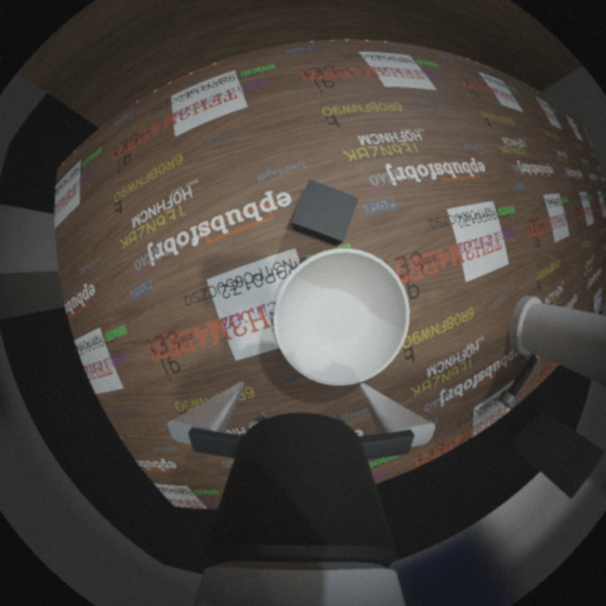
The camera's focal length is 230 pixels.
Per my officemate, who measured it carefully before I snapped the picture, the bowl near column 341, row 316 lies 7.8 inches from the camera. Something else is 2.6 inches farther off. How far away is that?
10.4 inches
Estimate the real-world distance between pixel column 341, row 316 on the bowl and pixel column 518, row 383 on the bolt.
11.2 inches
